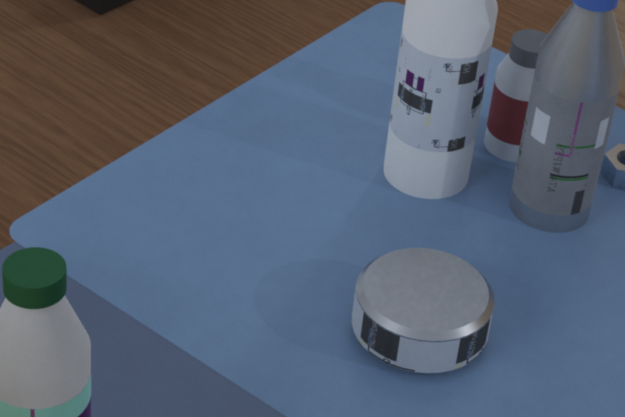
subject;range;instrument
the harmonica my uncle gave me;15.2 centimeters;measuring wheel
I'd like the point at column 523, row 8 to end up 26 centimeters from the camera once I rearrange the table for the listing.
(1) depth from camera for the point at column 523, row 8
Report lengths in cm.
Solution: The point at column 523, row 8 sits 263.3 centimeters from the camera.
